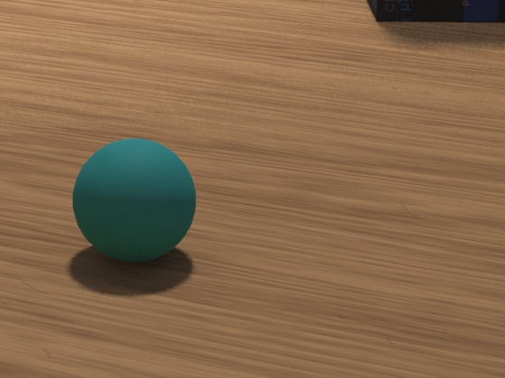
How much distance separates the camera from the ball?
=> I'd say 15.3 inches.
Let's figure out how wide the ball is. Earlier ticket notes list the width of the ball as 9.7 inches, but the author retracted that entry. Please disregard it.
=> Just about 1.2 inches.
